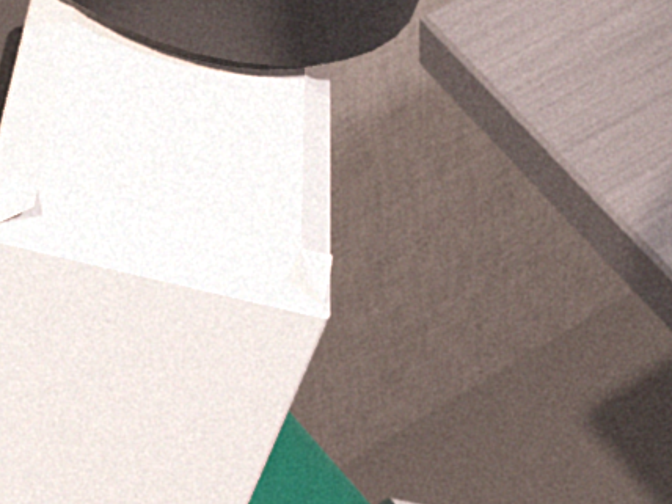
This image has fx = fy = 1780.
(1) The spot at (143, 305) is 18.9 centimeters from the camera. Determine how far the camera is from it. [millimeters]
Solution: 189 millimeters
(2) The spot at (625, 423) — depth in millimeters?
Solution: 1474 millimeters
